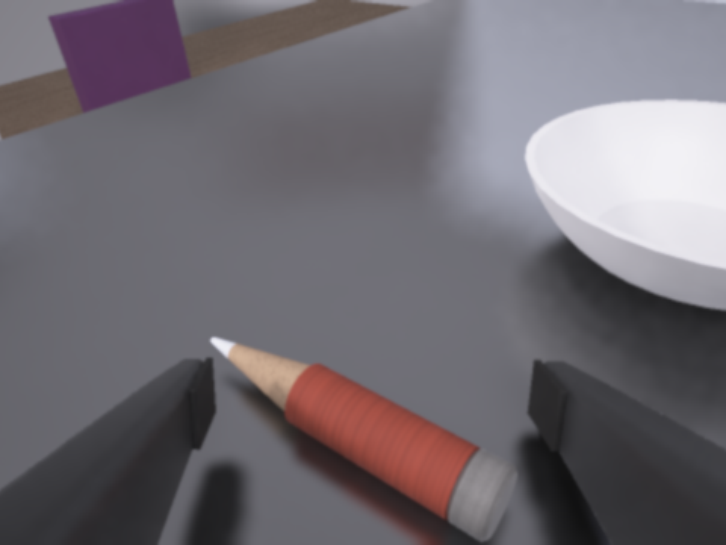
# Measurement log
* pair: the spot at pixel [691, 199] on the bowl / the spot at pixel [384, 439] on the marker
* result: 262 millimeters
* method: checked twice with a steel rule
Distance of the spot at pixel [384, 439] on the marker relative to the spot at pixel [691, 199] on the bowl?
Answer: 262 millimeters.
